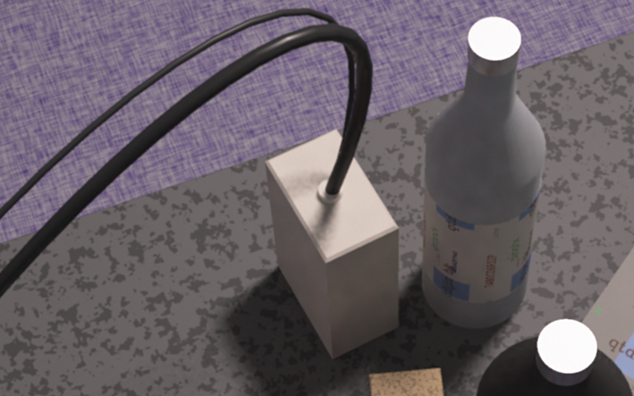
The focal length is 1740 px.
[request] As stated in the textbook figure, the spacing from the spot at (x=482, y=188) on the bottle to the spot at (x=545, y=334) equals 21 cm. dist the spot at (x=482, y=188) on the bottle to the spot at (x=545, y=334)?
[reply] 21 cm
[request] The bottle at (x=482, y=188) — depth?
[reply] Approx. 112.8 cm
